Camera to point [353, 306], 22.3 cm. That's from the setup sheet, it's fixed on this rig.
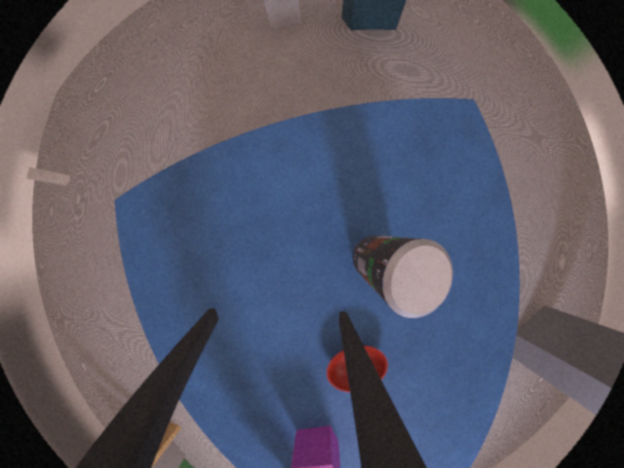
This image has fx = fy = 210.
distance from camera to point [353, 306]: 22.3 cm
